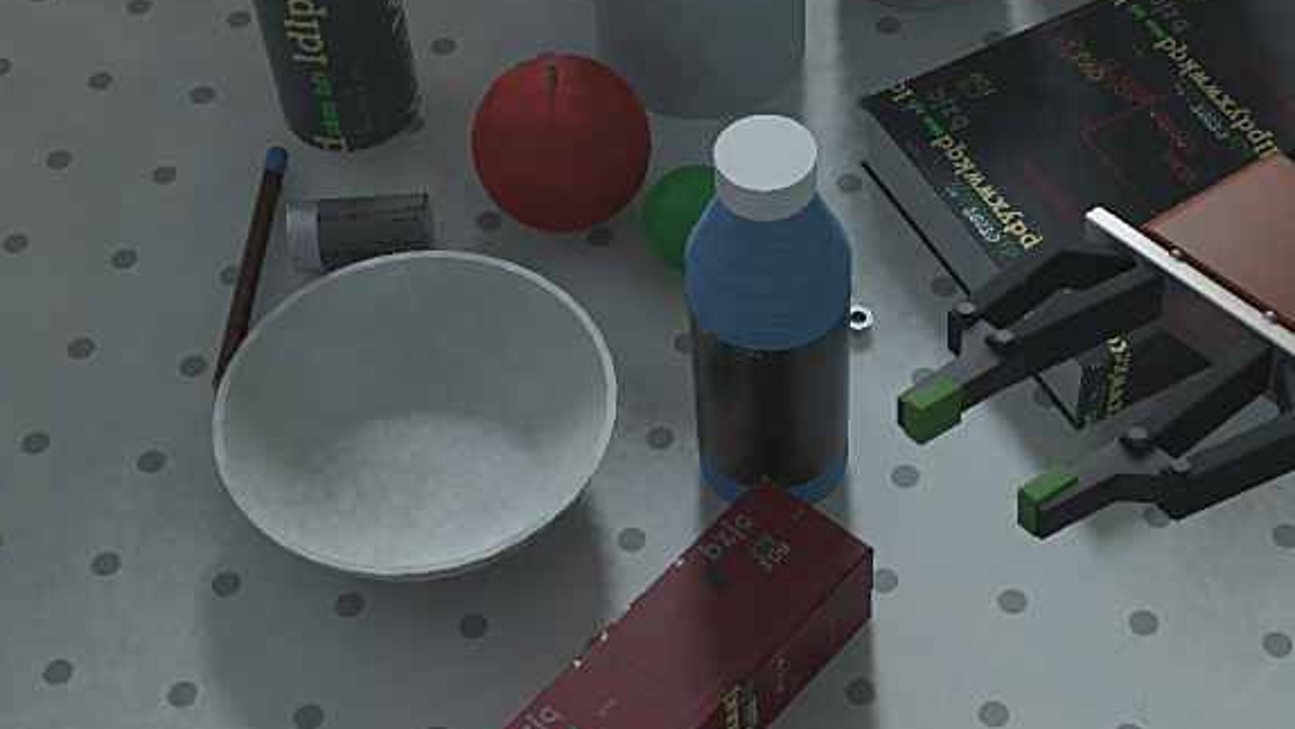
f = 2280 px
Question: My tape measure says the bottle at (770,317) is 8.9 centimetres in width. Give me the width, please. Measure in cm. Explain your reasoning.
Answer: Physical size = 8.9 cm (your figure)
There's nothing to calculate: the width is 8.9 cm.
